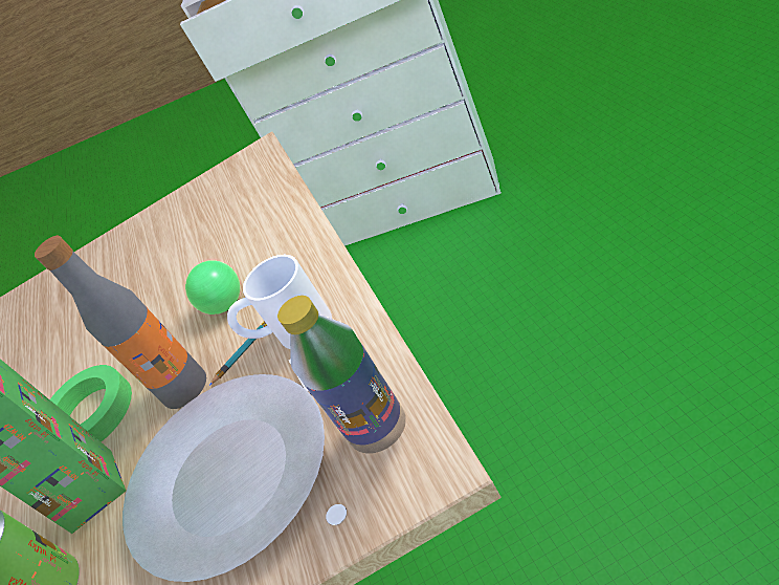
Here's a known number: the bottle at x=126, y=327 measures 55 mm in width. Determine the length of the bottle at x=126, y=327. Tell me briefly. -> The longest visible dimension of the bottle at x=126, y=327 is 222 mm.
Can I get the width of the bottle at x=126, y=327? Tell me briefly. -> Edge to edge, the bottle at x=126, y=327 spans 55 mm.
